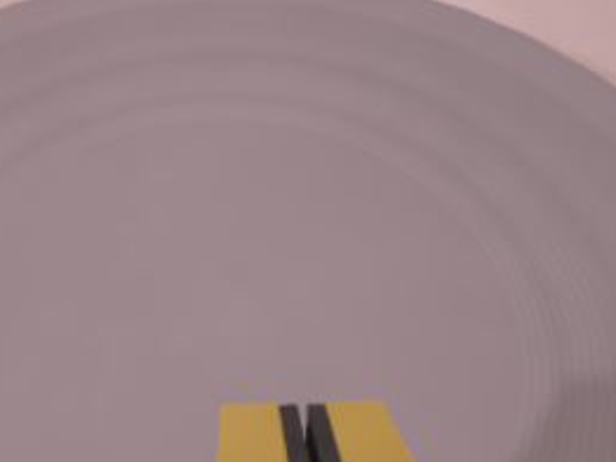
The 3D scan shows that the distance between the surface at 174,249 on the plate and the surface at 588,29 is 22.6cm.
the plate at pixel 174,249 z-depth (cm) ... 25.1
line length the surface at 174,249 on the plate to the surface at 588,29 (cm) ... 22.6
